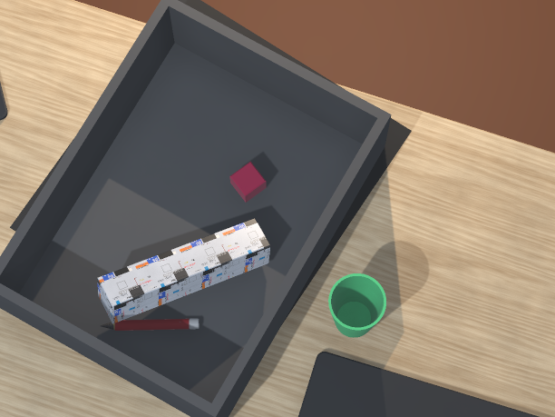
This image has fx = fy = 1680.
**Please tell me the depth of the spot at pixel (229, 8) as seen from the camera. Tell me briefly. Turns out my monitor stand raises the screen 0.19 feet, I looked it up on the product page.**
9 feet.

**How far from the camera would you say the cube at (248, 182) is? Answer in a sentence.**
I'd estimate 6.5 feet.

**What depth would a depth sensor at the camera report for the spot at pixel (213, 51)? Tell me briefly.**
6.6 feet.

